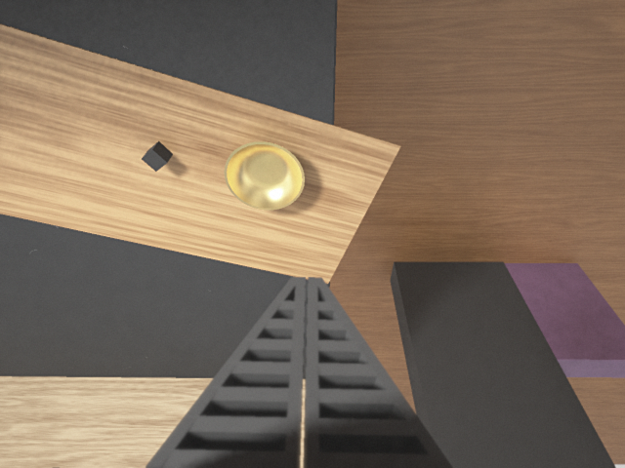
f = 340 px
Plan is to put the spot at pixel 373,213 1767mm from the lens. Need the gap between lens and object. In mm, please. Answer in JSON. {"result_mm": 1534}
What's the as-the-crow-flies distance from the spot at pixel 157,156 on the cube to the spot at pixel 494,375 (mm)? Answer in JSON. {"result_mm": 1399}
